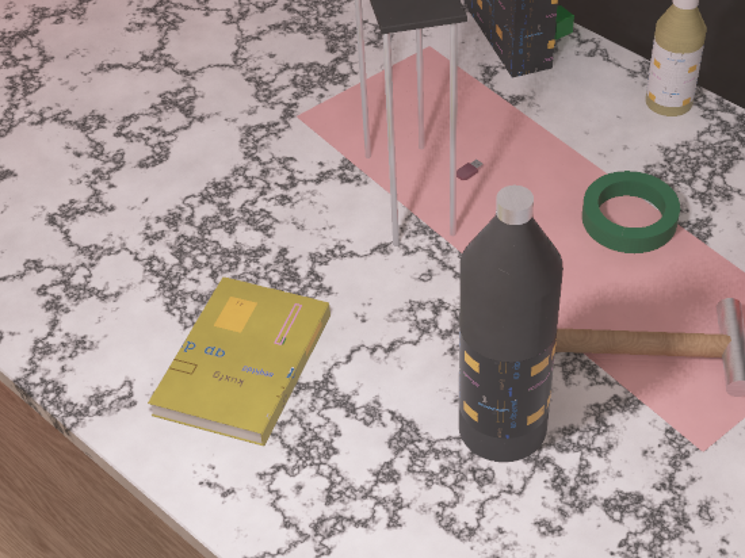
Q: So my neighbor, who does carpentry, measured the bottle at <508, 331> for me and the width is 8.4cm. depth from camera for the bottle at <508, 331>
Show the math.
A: Actual span = 8.4 cm (as stated)
Edge pixels: (459, 320), (556, 327)
Span in the image = √((556 - 459)² + (327 - 320)²) = 97 px
Focal length ≈ 1270 px
Distance = focal length × actual span / span in the image = 1270 × 8.4 / 97 = 110.0 cm
